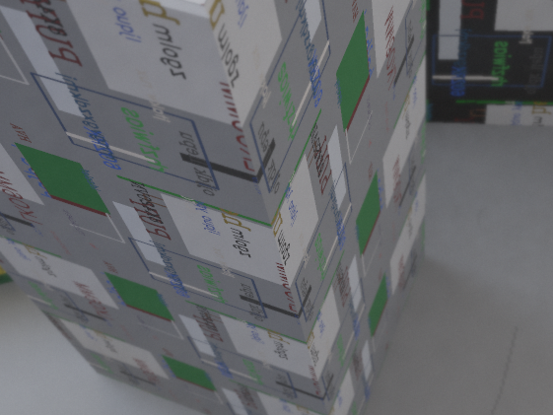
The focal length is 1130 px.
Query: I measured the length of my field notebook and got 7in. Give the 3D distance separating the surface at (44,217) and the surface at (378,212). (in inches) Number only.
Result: 2.8
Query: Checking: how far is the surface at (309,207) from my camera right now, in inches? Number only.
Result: 7
